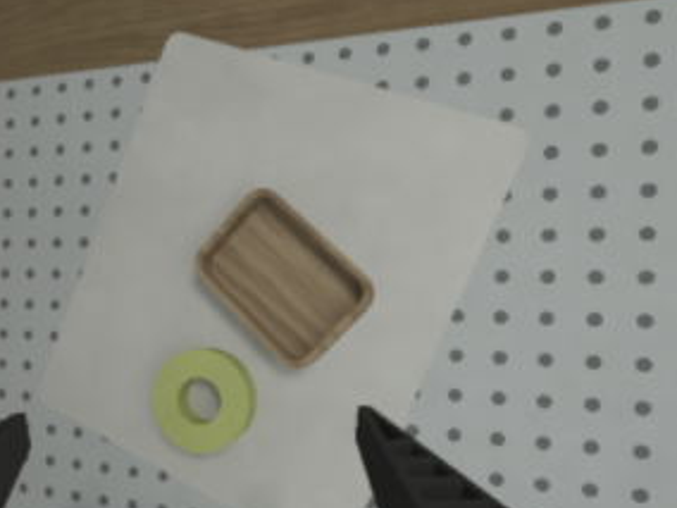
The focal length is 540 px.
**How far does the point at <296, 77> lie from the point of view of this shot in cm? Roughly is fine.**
Approximately 38 cm

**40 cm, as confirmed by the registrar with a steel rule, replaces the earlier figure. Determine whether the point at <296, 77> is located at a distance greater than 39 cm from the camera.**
Yes

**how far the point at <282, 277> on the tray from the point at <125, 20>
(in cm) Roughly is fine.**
Approximately 103 cm

